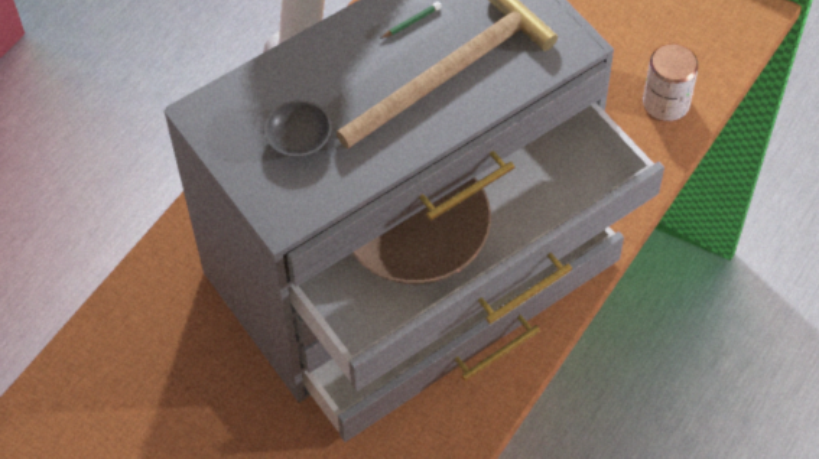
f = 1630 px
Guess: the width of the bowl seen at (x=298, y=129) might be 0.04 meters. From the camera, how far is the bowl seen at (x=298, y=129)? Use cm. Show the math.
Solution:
True size ~ 8.2 cm
Endpoints: (265, 129), (331, 129)
Size in pixels = 331 - 265 = 66 px
Depth = focal length * true size / size in pixels = 1630 * 8.2 / 66 = 202.5 cm
